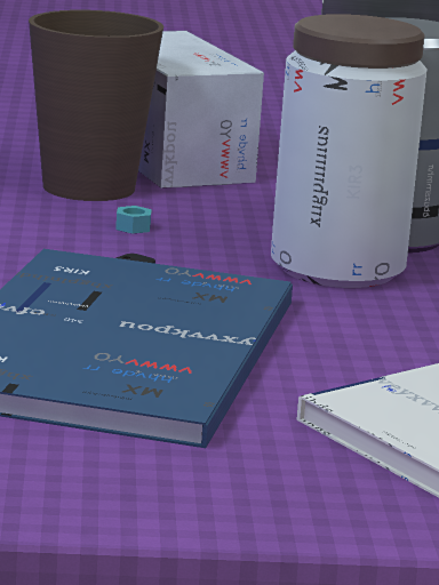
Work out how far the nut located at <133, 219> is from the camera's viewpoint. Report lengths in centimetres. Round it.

107 cm

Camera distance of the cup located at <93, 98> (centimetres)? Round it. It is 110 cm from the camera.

110 cm

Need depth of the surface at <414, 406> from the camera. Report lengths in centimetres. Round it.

83 cm

